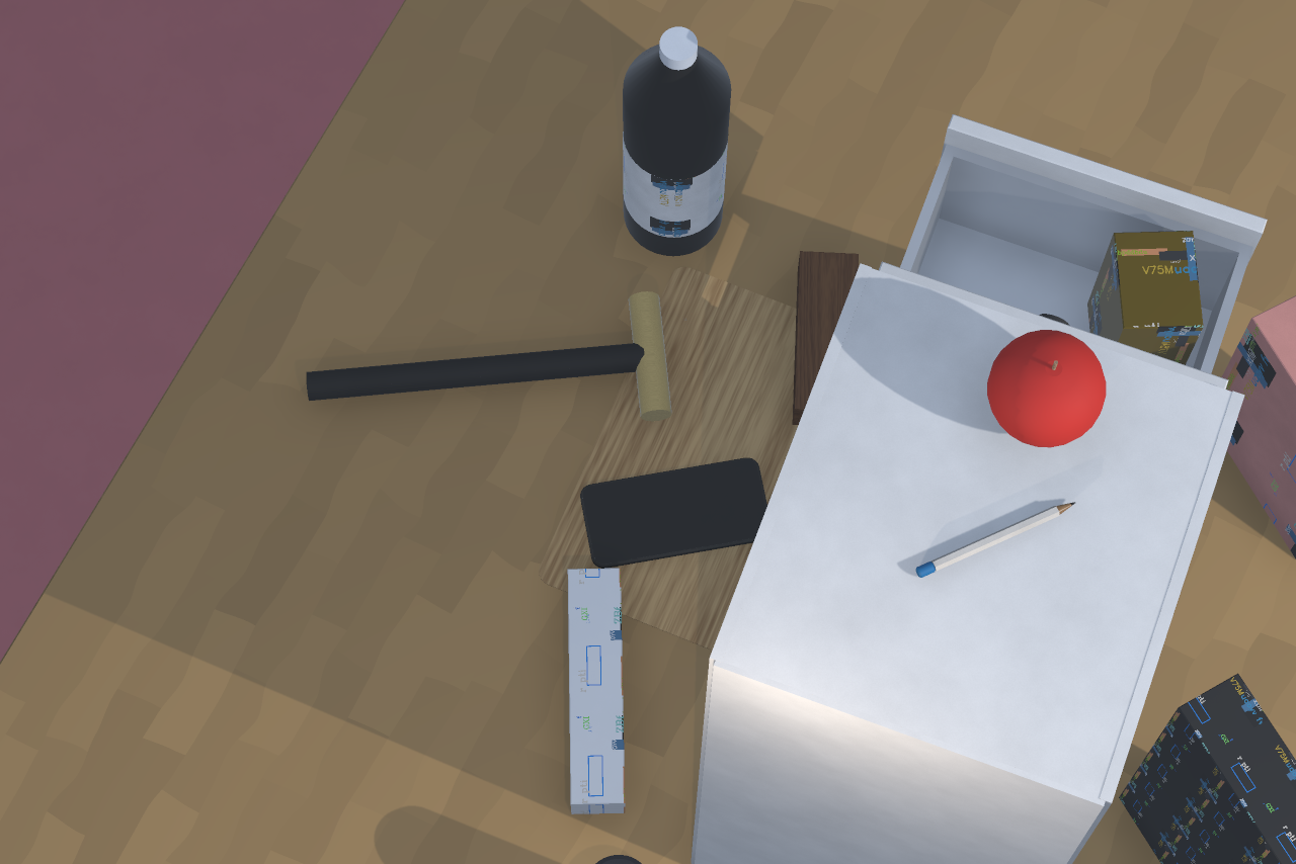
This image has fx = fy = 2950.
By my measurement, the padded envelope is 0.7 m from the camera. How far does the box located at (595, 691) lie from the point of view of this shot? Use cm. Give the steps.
Real span ≈ 20.4 cm
Edges: (594, 569), (597, 813)
Apparent span = √((597 − 594)² + (813 − 569)²) = 244 px
Depth = focal length × real span / apparent span = 2950 × 20.4 / 244 = 246.6 cm
